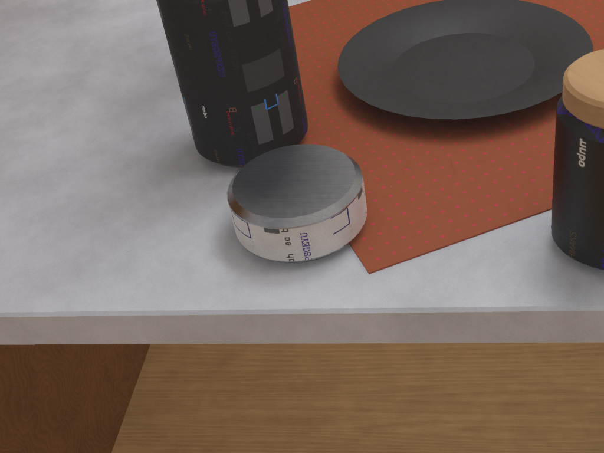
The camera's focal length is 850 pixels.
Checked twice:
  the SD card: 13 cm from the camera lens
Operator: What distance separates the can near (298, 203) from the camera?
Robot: about 50.6 cm
